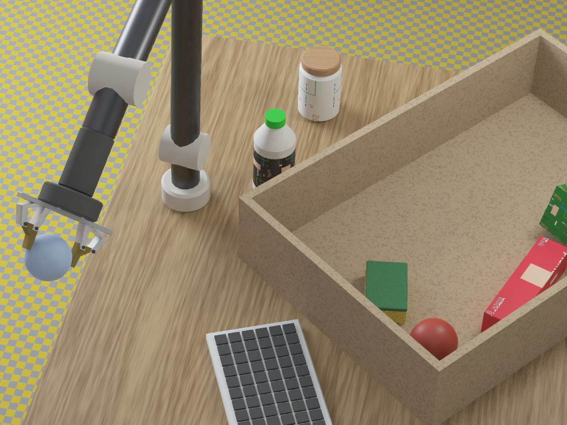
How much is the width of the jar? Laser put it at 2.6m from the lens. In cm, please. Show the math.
Distance = 260.0 cm (as stated)
Edge pixels: (299, 82), (340, 85)
Size in pixels = sqrt((340 - 299)^2 + (85 - 82)^2) = 41 px
Focal length: about 1670 px
Actual size = distance * size in pixels / focal length = 260.0 * 41 / 1670 = 6.4 cm
